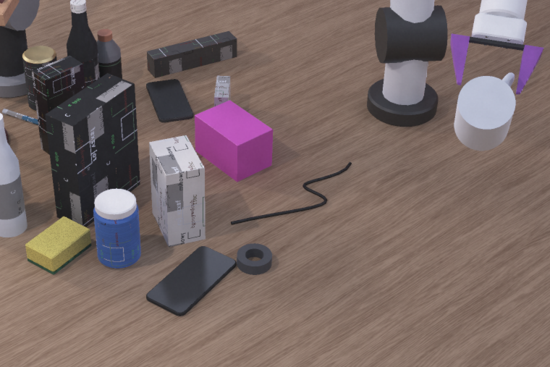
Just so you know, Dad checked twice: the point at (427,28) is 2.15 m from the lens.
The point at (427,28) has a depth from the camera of 2.15 m.
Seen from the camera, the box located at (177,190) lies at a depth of 1.86 m.
